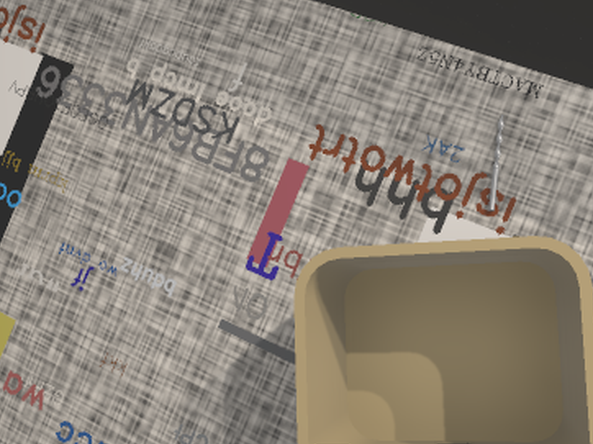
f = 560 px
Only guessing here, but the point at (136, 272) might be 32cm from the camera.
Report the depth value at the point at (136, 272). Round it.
Maybe 34cm.
